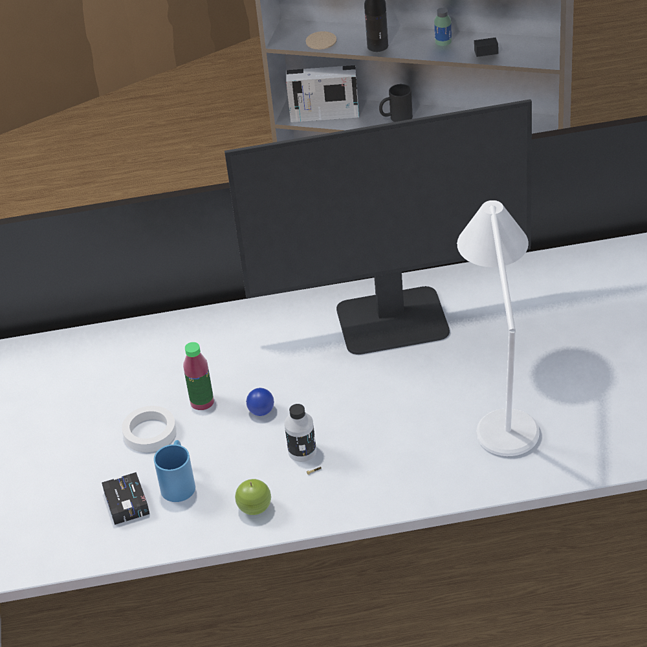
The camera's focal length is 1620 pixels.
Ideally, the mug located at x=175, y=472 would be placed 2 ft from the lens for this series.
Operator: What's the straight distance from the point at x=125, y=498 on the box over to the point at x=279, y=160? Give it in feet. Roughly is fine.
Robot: 2 ft.
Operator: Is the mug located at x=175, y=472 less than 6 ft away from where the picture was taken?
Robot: No.
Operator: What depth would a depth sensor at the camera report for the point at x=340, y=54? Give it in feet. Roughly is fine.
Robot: 15 ft.
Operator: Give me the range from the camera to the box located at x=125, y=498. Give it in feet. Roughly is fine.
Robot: 10 ft.
